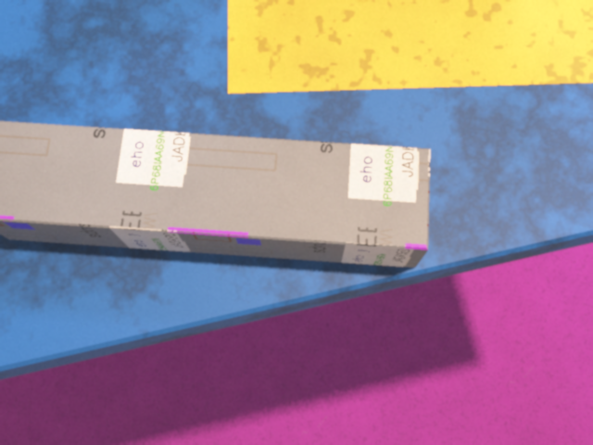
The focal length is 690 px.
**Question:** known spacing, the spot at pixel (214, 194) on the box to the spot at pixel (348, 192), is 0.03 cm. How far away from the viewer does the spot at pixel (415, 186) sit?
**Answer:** 30.9 cm

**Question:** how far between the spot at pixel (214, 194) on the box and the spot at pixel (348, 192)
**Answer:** That 0.03 cm doesn't fit this picture. I'd estimate 6 cm.

